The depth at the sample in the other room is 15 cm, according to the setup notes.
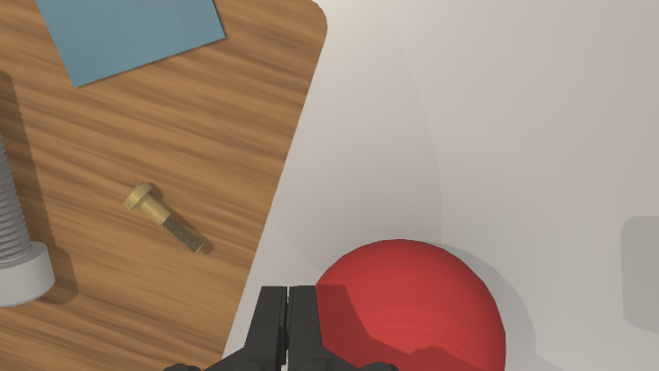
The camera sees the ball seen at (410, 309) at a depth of 16 cm.
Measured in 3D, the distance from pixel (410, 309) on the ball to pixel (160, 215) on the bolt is 10 cm.
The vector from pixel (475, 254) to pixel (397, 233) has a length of 3 cm.
